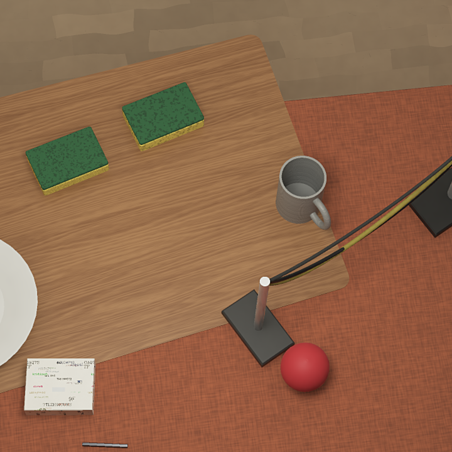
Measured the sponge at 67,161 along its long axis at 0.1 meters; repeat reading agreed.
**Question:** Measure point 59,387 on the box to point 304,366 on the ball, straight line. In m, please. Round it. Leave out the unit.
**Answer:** 0.3

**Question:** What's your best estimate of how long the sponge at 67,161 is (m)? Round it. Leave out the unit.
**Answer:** 0.1

